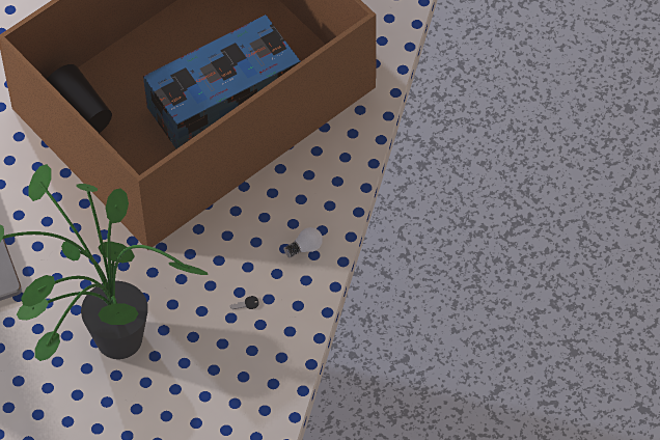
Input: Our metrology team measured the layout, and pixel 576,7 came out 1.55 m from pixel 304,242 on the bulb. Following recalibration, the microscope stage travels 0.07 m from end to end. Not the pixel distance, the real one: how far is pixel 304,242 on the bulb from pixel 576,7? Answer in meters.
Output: 1.55 m
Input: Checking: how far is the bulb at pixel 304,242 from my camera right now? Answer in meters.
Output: 4.63 m
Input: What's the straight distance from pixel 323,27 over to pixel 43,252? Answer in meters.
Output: 0.66 m
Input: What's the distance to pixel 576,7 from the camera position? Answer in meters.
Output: 5.97 m
